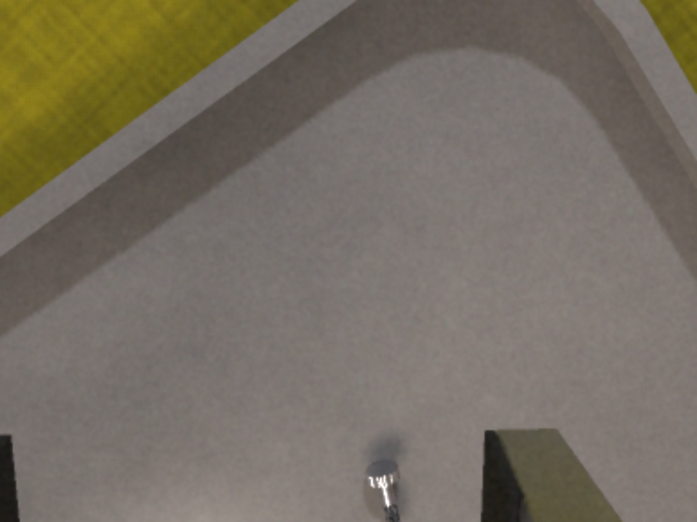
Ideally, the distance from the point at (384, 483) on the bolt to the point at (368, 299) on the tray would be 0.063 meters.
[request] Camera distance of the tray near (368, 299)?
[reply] Roughly 0.254 meters from the viewpoint.
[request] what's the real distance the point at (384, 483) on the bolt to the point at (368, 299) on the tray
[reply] Roughly 0.051 meters.
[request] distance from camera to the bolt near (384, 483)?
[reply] Somewhere near 0.259 meters.
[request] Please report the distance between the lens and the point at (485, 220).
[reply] I'd say 0.248 meters.
